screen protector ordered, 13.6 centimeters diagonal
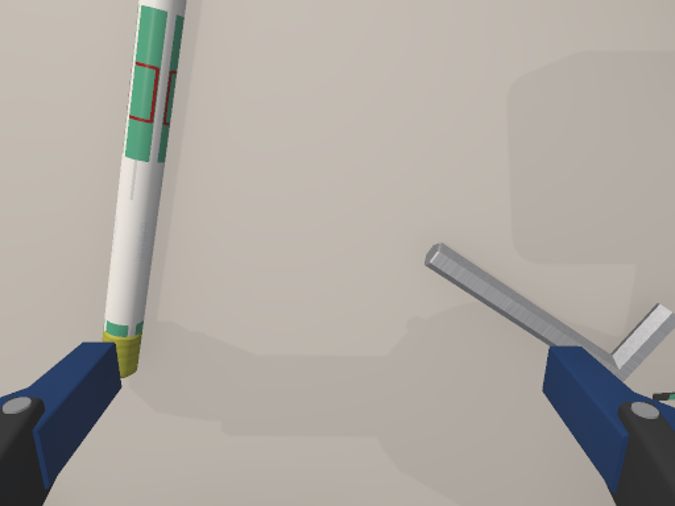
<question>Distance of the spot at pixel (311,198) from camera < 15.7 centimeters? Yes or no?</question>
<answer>Yes</answer>
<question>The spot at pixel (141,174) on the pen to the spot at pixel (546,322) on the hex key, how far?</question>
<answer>11.4 centimeters</answer>
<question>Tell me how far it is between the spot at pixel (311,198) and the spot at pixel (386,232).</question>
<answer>2.3 centimeters</answer>
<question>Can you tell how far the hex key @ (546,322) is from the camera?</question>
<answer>13.7 centimeters</answer>
